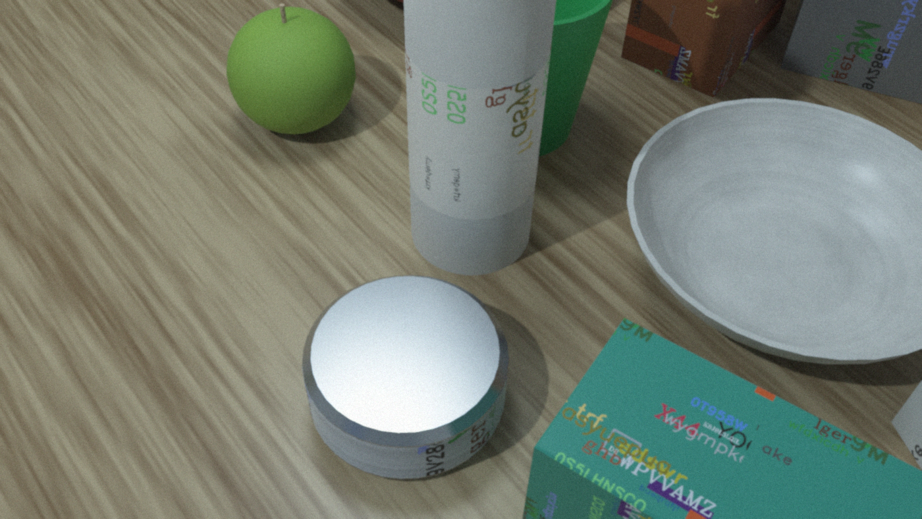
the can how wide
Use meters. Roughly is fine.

around 0.08 m

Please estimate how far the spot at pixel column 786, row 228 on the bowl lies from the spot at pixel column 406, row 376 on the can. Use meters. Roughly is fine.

around 0.22 m

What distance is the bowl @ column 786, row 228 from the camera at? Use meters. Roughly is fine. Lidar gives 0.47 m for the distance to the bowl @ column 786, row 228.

0.47 m

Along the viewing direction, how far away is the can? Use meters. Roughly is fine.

around 0.37 m

